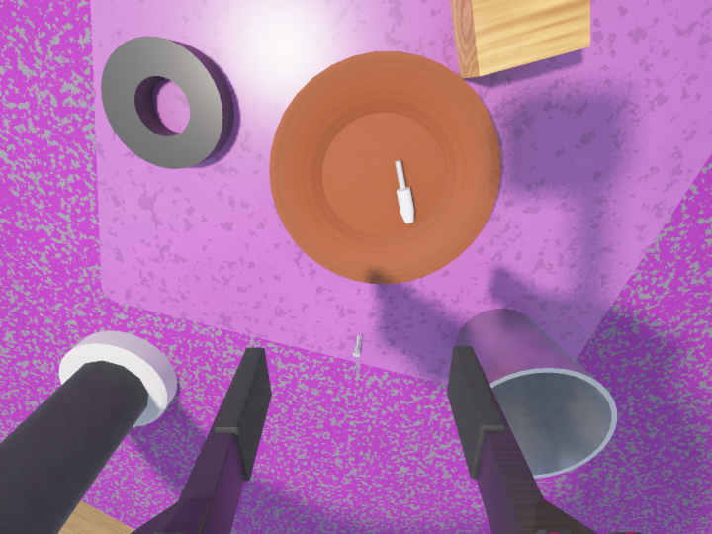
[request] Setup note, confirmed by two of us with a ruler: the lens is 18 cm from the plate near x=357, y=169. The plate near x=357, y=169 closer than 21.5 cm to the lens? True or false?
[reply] true
